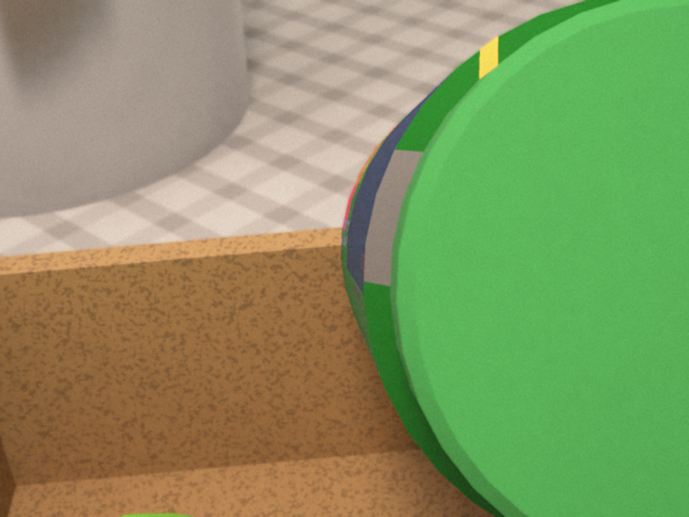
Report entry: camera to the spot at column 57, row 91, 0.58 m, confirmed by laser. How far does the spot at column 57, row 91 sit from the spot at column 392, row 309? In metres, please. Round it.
0.43 m

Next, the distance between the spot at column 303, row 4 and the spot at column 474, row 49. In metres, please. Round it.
0.17 m

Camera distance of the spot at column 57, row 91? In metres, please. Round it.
0.58 m

